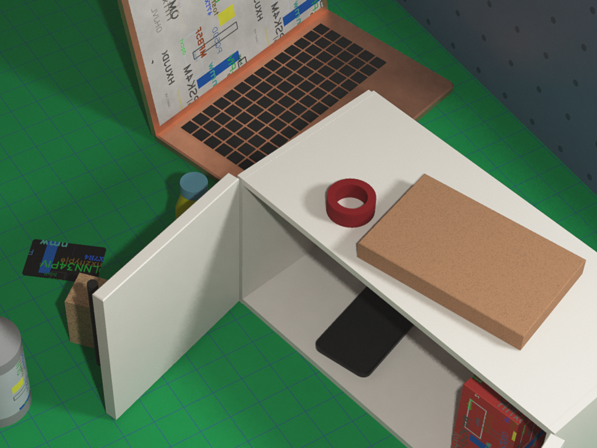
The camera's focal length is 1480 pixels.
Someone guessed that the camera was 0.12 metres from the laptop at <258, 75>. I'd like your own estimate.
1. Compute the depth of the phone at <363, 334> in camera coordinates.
1.6 metres
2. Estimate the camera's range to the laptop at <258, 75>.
1.87 metres
